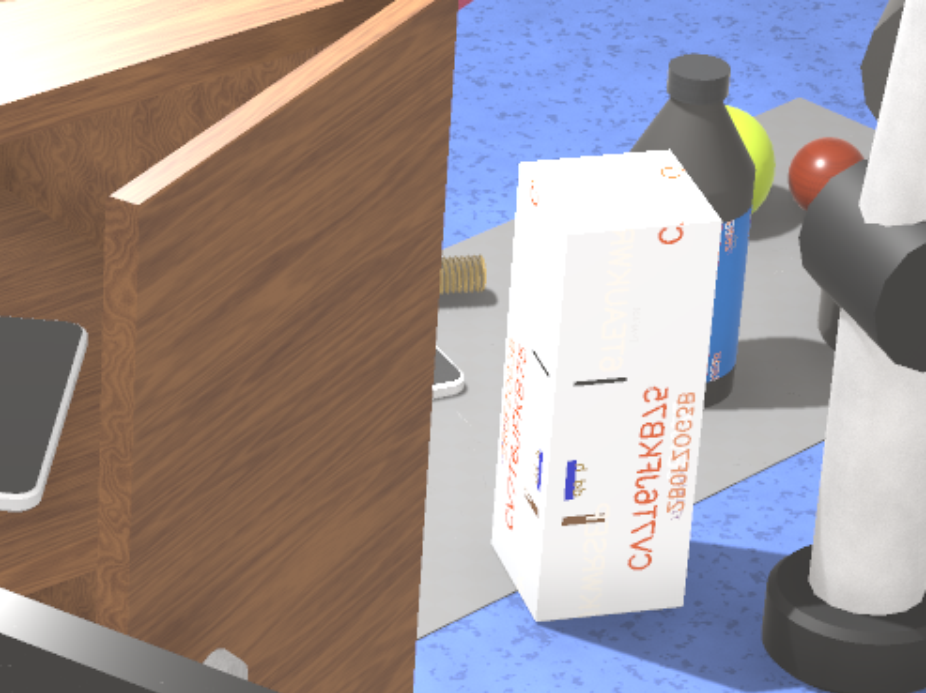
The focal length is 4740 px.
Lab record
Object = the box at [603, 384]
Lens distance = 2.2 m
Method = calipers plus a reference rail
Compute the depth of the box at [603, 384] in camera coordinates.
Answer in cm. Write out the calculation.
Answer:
Distance from the camera ≈ 220.0 cm (your figure)
Answer: 220.0 cm
